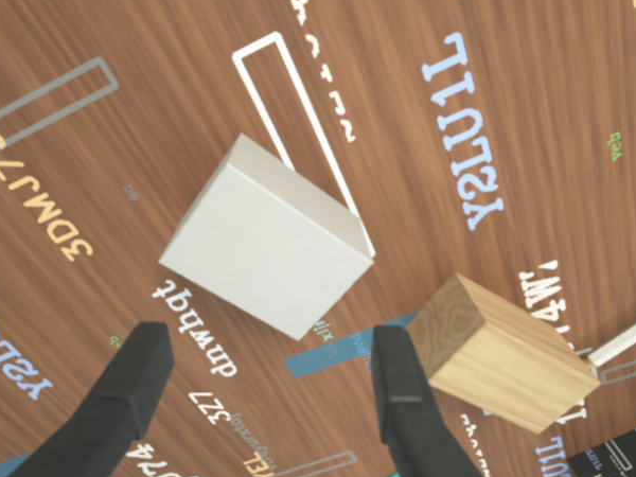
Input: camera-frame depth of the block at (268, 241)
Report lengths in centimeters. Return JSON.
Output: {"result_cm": 17.9}
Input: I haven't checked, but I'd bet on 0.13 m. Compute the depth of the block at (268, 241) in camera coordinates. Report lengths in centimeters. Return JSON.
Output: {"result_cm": 17.9}
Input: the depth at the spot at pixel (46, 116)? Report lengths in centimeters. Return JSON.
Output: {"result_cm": 19.9}
